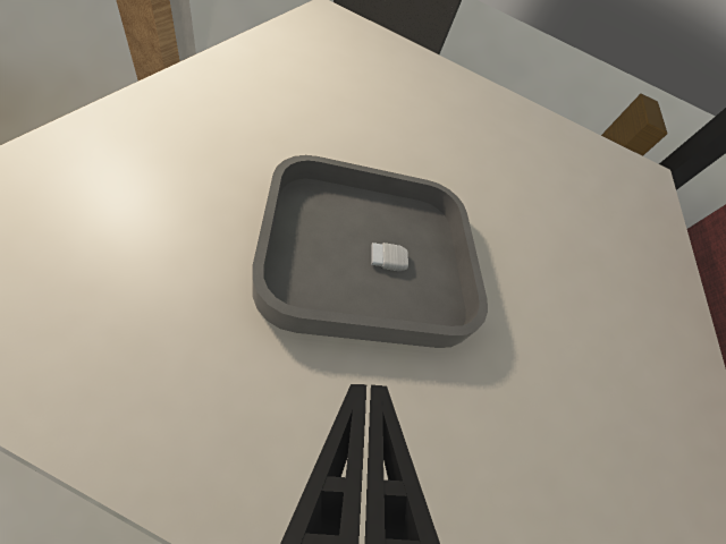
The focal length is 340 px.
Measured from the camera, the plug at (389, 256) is 12.2 inches away.
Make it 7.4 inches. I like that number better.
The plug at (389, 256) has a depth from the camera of 12.2 inches.
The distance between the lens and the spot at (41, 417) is 7.7 inches.
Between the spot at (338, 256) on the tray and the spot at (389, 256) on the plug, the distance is 1.8 inches.
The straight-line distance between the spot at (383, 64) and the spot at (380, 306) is 17.3 inches.
